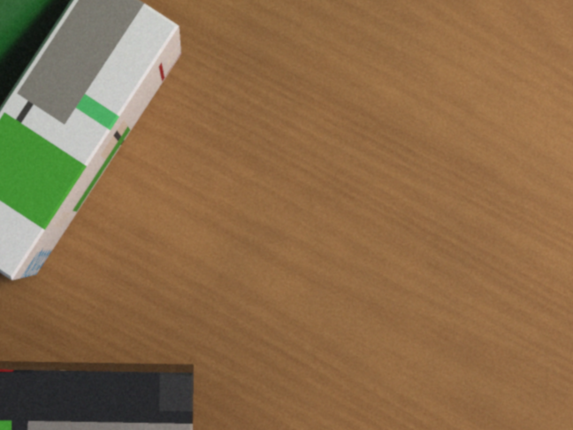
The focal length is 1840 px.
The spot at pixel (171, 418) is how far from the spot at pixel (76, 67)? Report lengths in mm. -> 112 millimetres
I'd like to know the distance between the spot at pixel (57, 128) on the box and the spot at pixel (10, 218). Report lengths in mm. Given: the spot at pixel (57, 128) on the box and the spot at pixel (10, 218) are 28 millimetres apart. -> 28 millimetres
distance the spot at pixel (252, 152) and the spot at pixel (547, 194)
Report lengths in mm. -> 95 millimetres
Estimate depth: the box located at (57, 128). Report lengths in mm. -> 507 millimetres
